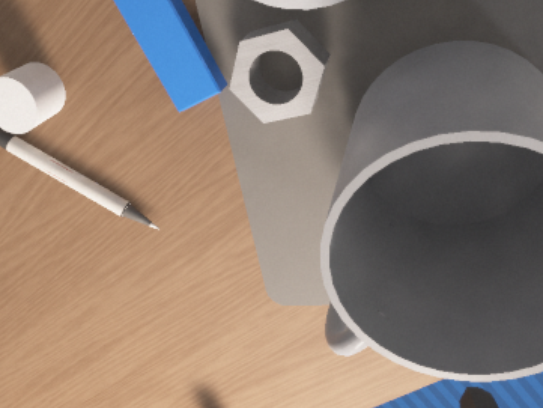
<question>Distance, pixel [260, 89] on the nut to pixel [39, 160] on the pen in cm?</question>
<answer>About 13.8 cm.</answer>
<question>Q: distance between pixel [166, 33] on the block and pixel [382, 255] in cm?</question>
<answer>~13.9 cm</answer>
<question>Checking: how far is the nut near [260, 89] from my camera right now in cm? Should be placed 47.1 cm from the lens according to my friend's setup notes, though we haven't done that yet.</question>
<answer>Estimated at 27.9 cm.</answer>
